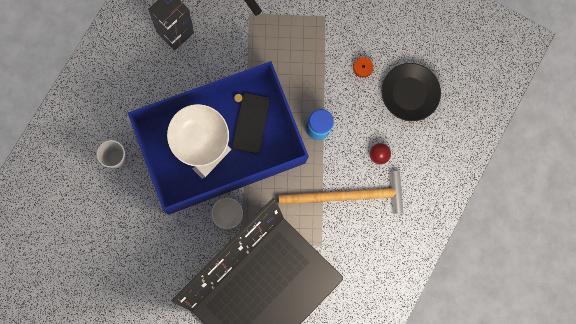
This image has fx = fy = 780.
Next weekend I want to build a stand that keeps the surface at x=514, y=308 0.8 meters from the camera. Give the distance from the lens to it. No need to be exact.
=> 2.9 meters.
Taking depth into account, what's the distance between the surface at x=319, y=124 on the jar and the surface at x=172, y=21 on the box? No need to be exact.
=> 0.4 meters.
